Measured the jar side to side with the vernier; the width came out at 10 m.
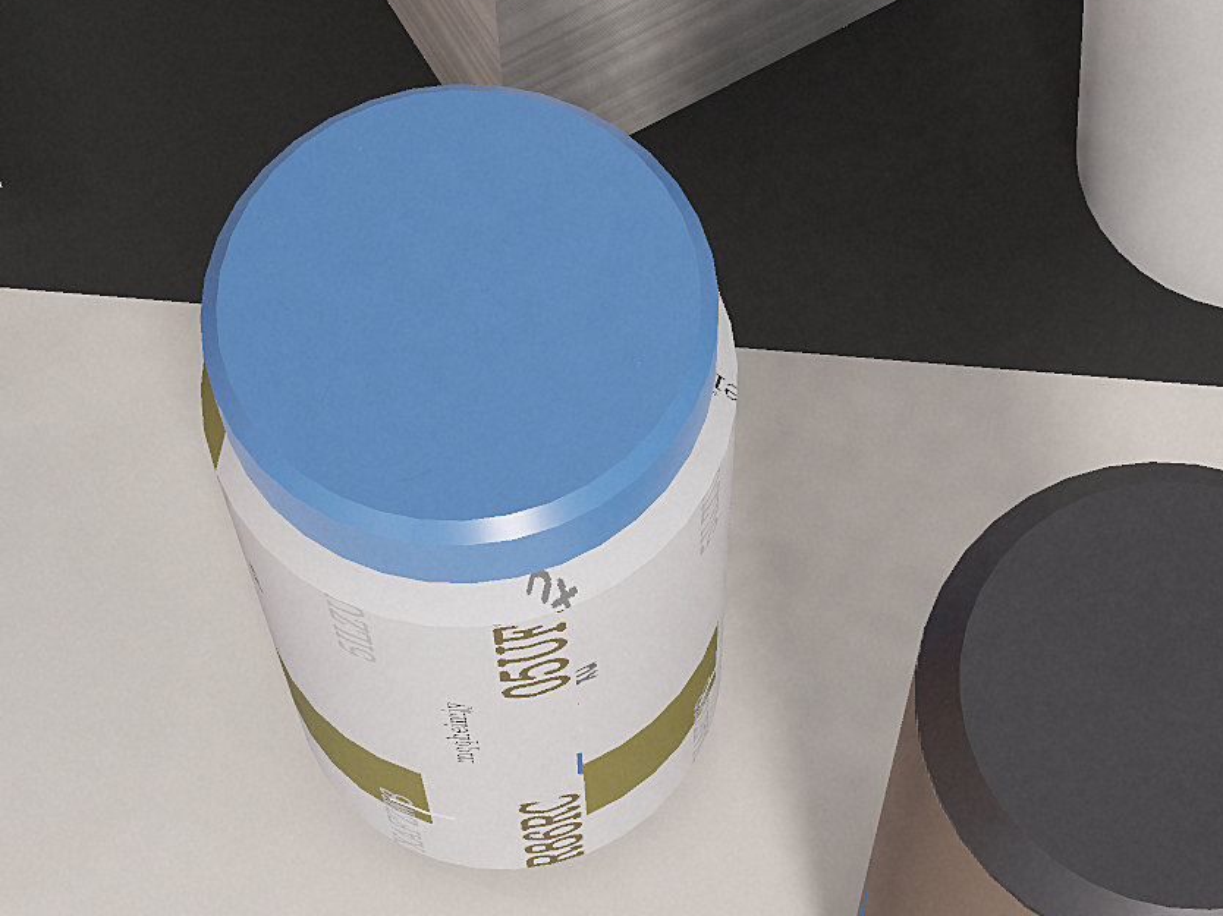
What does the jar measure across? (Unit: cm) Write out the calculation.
10 m can't be right, so I'll go by the picture.
Depth ≈ 33.4 cm
Opposite edges: (219, 481), (732, 472)
Span in pixels = √((732 − 219)² + (481 − 472)²) = 513 px
Focal length ≈ 2900 px
Actual span = depth × span in pixels / focal length = 33.4 × 513 / 2900 = 5.9 cm
